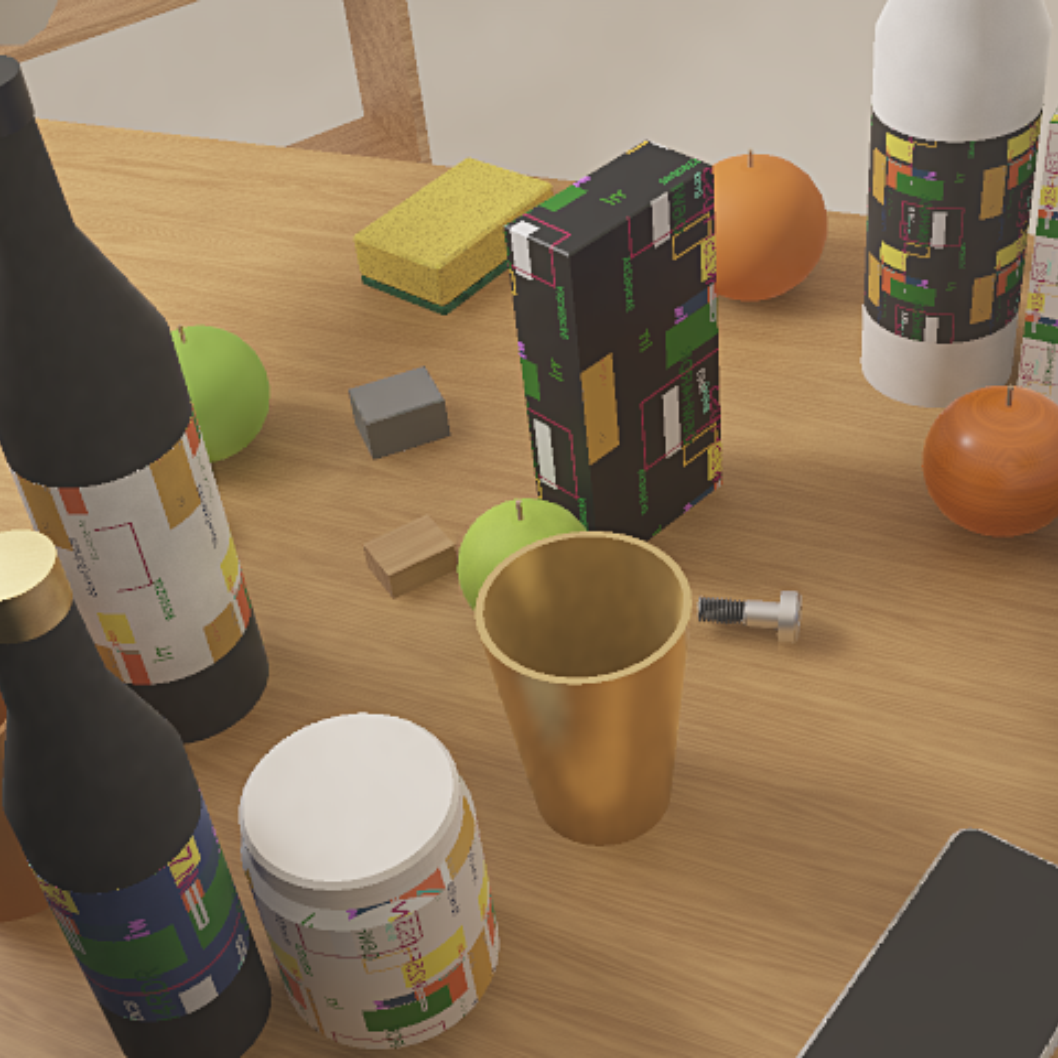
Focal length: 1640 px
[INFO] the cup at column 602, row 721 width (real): 7.1 centimetres.
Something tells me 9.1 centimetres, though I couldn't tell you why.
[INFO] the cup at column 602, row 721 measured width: 7.1 centimetres.
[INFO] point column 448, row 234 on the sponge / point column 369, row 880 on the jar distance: 50.3 centimetres.
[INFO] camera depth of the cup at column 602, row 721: 58.9 centimetres.
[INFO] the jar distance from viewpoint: 53.3 centimetres.
